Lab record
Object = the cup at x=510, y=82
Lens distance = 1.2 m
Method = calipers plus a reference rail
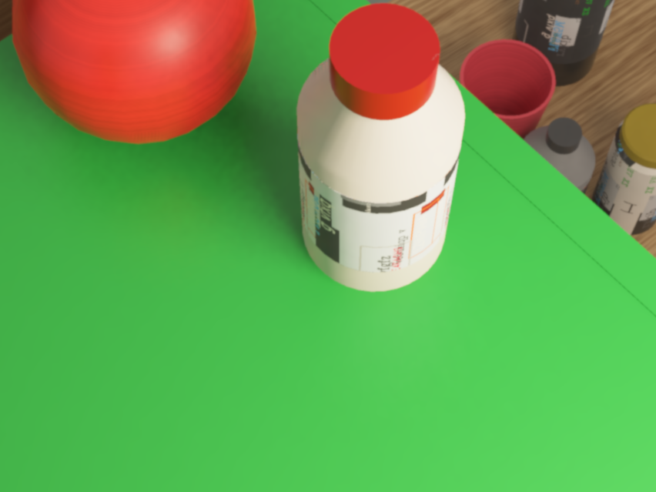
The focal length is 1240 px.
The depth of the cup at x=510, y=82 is 1.2 m.
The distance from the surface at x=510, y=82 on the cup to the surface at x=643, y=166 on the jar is 0.178 m.
